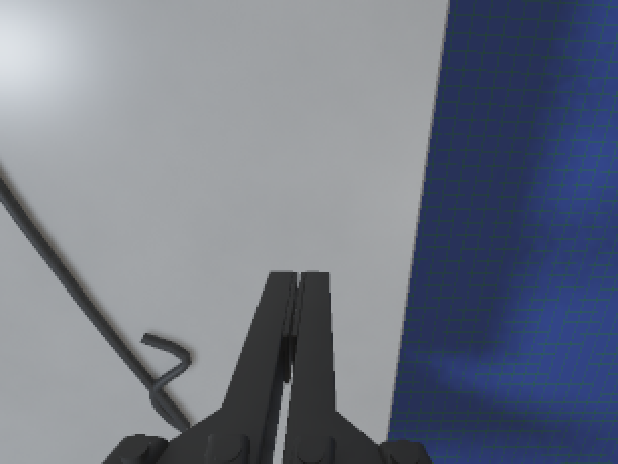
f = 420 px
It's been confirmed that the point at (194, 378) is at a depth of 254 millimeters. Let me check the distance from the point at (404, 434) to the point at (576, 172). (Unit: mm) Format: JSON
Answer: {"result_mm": 703}
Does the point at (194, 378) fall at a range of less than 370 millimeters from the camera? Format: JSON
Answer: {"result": true}
